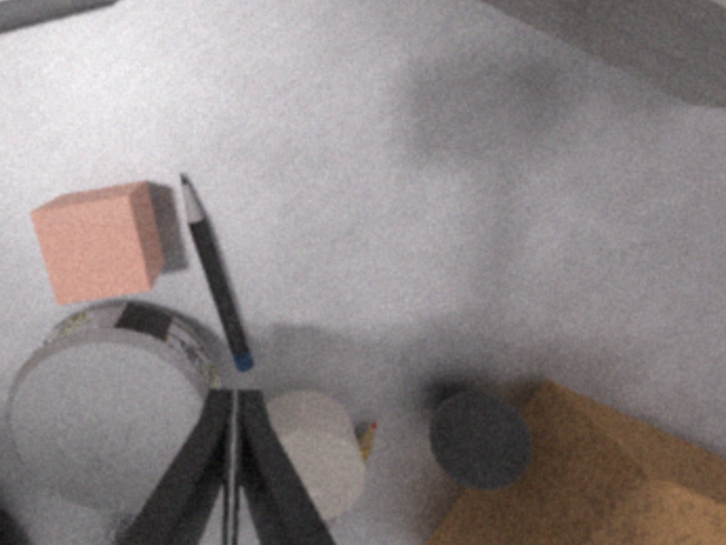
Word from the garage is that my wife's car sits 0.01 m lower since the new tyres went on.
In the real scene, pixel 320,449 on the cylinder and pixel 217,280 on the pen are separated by 0.079 m, point to point.
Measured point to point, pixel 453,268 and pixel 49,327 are 0.173 m apart.
